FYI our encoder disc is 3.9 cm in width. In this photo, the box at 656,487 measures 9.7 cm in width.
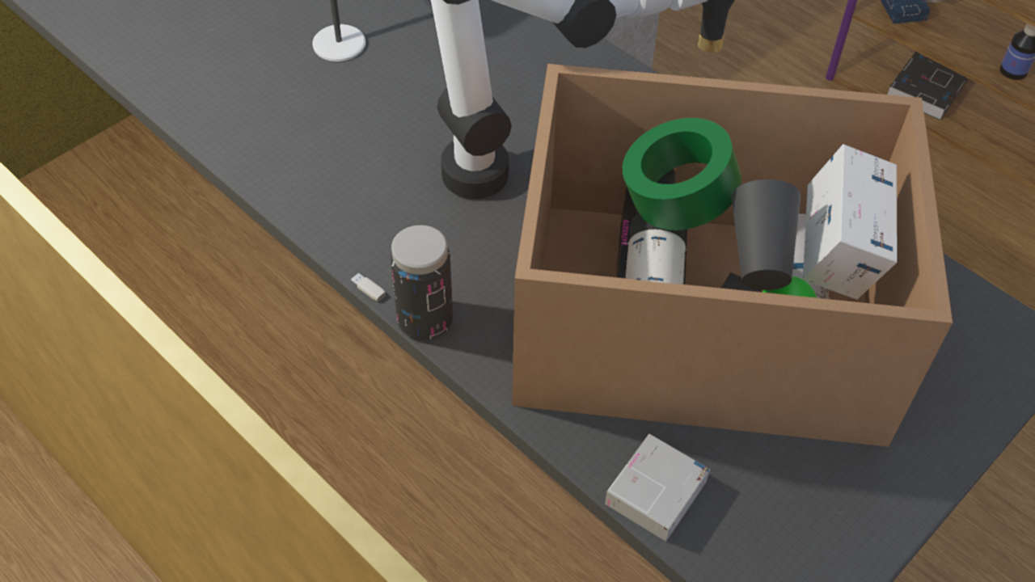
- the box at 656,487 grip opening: 9.7 cm
